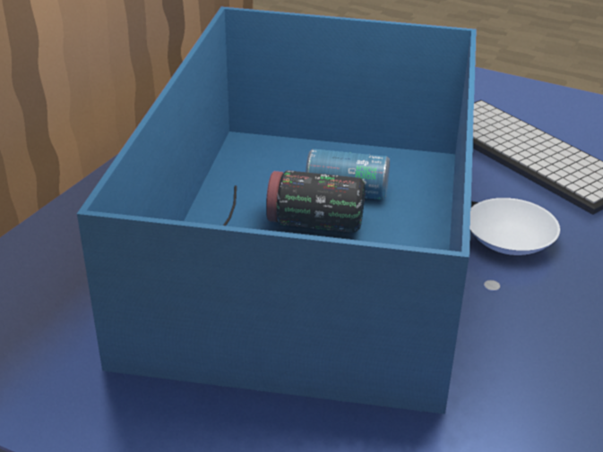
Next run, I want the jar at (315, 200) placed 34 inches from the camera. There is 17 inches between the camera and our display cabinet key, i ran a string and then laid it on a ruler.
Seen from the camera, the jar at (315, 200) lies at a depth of 48.4 inches.
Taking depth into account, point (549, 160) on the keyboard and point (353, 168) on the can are 13.7 inches apart.
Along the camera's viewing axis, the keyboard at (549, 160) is 56.1 inches out.
